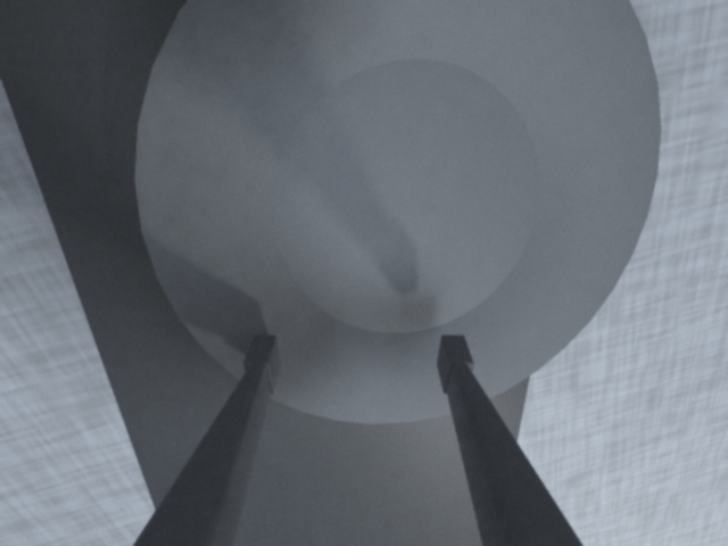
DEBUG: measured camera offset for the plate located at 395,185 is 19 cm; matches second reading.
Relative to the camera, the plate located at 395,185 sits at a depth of 19 cm.
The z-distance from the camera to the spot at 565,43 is 16.7 cm.
